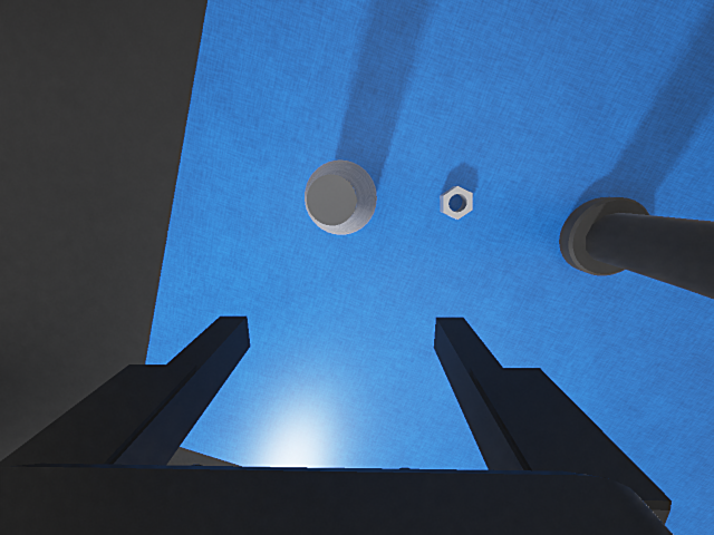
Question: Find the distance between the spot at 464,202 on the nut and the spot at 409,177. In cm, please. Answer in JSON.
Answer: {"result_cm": 6.9}

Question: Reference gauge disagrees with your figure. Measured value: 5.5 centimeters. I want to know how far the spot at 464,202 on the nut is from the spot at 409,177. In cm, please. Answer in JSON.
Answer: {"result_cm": 5.5}

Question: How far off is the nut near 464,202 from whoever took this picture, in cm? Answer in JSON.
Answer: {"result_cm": 26.4}

